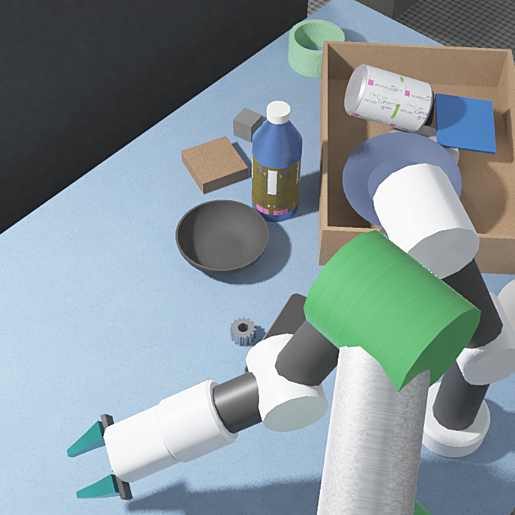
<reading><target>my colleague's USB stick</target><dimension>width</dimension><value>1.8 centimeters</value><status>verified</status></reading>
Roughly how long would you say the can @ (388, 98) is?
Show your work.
Depth ≈ 123.9 cm
Edge pixels: (347, 86), (430, 110)
Size in the image = √((430 − 347)² + (110 − 86)²) = 86 px
Focal length ≈ 860 px
True size = depth × size in the image / focal length = 123.9 × 86 / 860 = 12.4 cm
